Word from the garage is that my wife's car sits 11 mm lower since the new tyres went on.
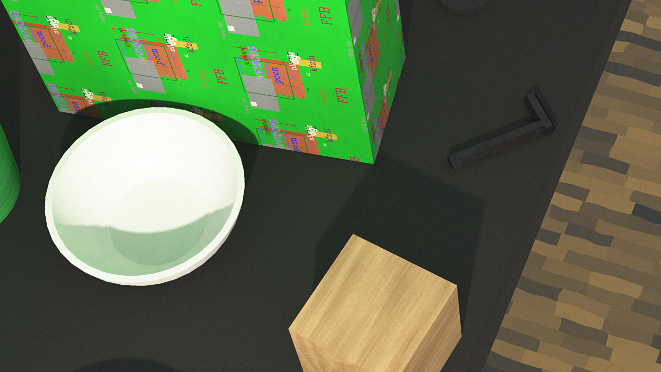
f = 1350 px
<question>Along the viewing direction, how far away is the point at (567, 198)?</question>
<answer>1389 mm.</answer>
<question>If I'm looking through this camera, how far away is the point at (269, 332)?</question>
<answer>557 mm.</answer>
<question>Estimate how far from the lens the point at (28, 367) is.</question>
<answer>562 mm.</answer>
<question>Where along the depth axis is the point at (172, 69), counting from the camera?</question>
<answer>569 mm.</answer>
